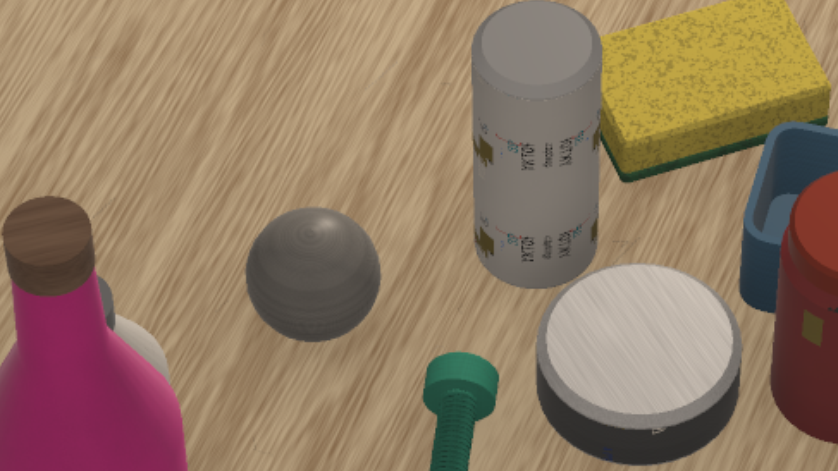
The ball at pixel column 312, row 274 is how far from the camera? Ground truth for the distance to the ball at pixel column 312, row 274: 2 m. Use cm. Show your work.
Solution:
Distance ~ 200.0 cm (as stated)
No estimate is needed, so the answer is 200.0 cm.
